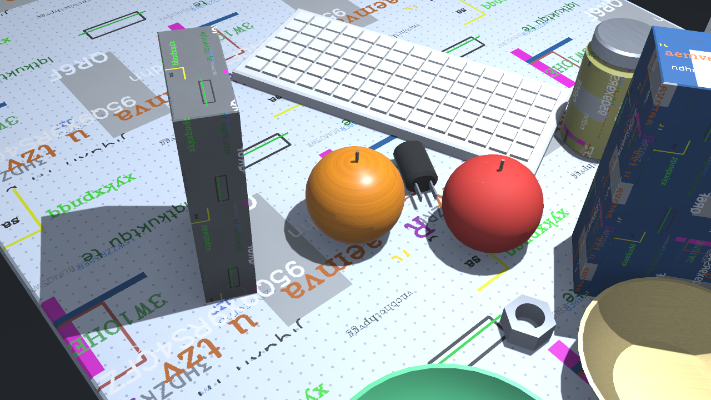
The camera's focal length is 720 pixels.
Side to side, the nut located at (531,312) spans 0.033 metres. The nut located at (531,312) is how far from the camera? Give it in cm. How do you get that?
Physical size: about 3.3 cm (as stated)
Edges: (502, 314), (553, 331)
Apparent size = sqrt((553 - 502)^2 + (331 - 314)^2) = 54 px
Depth = focal length * physical size / apparent size = 720 * 3.3 / 54 = 44.0 cm
